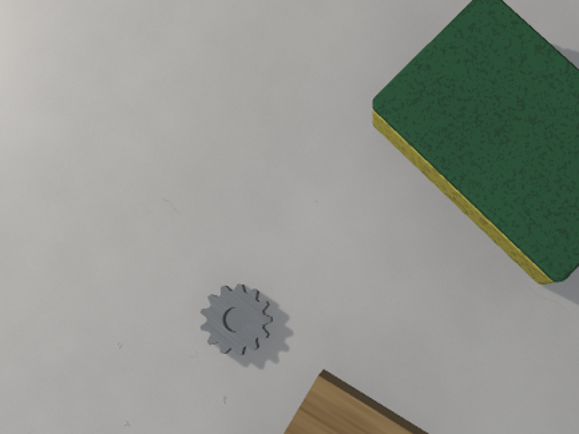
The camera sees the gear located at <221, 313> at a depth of 305 mm.
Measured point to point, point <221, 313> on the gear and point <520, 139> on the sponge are 121 mm apart.
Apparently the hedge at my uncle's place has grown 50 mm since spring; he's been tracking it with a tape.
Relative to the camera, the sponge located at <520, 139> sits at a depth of 278 mm.
